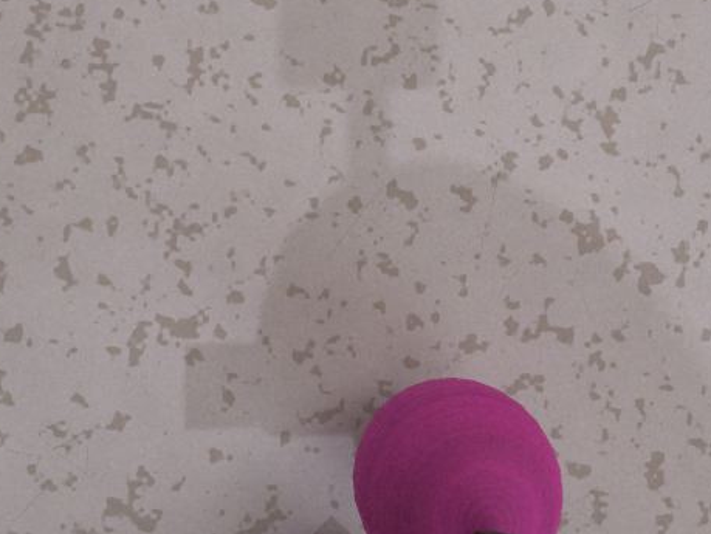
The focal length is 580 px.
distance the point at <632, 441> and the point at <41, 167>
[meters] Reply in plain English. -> approx 0.253 m
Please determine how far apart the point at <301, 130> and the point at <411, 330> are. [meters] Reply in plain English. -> 0.088 m or so.
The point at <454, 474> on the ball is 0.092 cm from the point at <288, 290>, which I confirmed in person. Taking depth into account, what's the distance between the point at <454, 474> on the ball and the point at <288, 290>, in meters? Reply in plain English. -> That 0.092 cm doesn't fit this picture. I'd estimate 0.092 m.
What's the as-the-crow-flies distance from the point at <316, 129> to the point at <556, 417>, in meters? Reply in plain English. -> Roughly 0.147 m.
